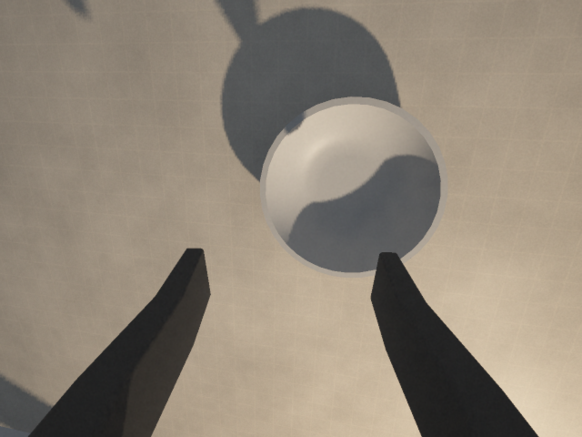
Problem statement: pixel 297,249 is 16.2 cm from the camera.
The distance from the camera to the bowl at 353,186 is 16.6 cm.
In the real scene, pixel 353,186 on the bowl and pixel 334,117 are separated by 3.9 cm, point to point.
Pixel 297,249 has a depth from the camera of 16.2 cm.
